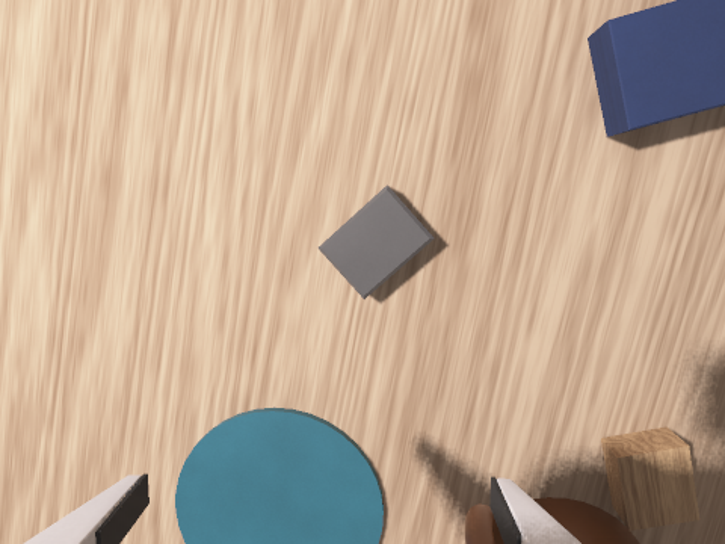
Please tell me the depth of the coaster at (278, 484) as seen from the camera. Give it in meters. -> approx. 0.231 m
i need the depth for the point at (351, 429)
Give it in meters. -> approx. 0.228 m
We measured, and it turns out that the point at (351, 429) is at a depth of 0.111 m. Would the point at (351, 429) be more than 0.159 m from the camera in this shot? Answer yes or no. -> no
